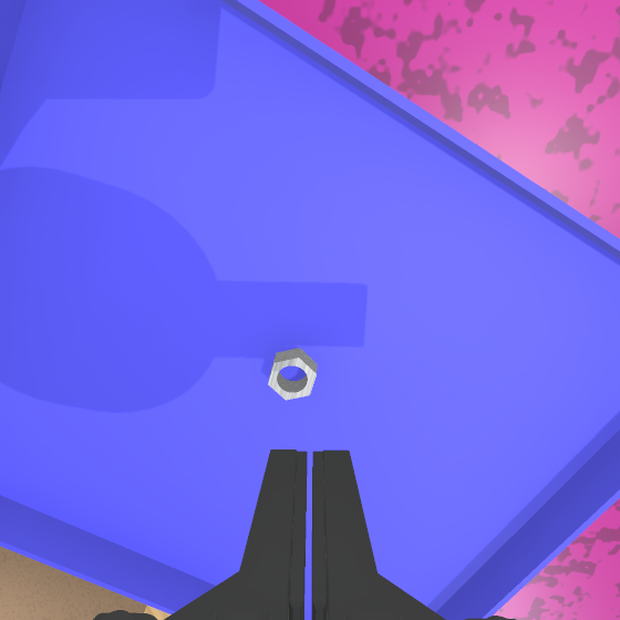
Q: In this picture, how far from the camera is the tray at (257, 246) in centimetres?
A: Depth: 12.6 cm.
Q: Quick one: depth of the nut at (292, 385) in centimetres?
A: It's about 13.9 cm away.
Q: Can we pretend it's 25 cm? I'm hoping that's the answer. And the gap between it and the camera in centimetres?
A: The camera is 13.9 cm from the nut at (292, 385).
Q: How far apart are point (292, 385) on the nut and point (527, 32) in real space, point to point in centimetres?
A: The distance is about 11 cm.
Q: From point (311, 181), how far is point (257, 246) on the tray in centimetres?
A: Looks like 2.3 cm.
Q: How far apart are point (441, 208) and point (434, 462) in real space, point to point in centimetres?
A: About 8.3 cm apart.
